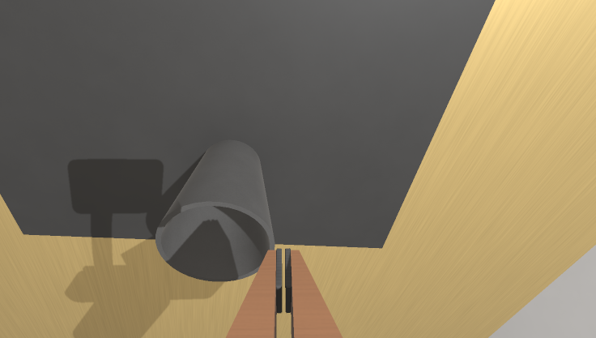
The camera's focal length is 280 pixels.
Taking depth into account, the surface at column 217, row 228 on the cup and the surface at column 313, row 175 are 9.3 cm apart.
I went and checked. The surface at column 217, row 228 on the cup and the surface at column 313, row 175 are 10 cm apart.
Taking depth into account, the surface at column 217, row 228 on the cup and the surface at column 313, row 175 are 10 cm apart.
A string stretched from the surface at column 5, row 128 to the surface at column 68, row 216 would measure 9.5 cm.
